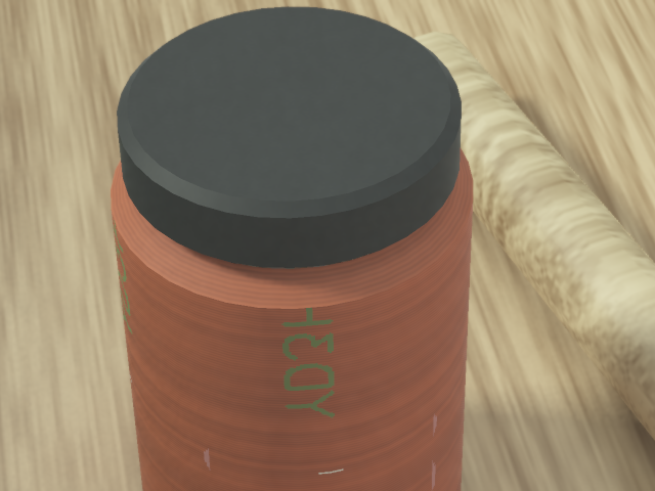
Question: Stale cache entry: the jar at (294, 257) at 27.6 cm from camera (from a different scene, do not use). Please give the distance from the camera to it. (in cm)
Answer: Roughly 33.8 cm from the viewpoint.

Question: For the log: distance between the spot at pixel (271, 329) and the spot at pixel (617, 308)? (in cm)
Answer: Somewhere around 11.9 cm.

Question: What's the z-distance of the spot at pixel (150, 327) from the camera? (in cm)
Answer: The camera is 36.1 cm from the spot at pixel (150, 327).

